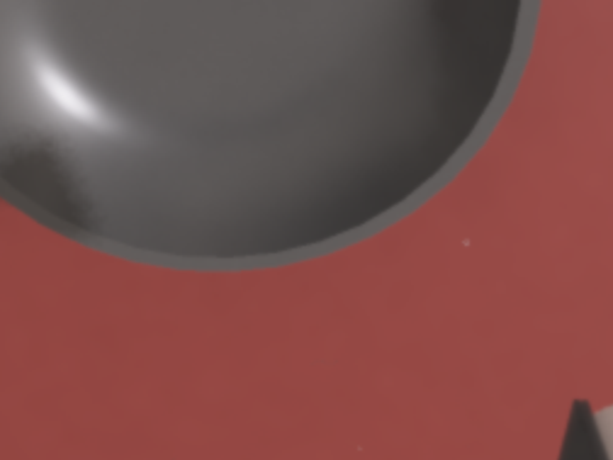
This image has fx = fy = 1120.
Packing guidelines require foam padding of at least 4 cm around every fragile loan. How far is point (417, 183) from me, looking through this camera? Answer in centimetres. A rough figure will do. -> 18
